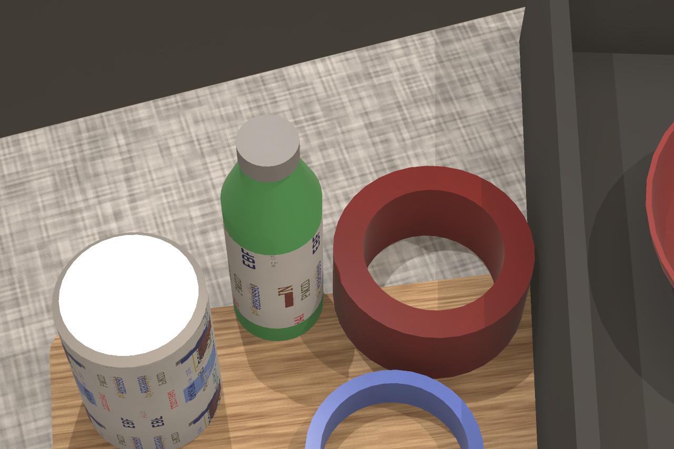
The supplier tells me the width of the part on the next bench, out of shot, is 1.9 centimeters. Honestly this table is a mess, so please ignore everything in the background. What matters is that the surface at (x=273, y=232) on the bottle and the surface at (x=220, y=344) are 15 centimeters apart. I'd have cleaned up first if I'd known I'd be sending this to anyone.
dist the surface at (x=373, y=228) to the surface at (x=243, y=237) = 13.7 centimeters
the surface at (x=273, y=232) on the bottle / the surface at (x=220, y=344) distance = 15 centimeters
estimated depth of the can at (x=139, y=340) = 82.2 centimeters
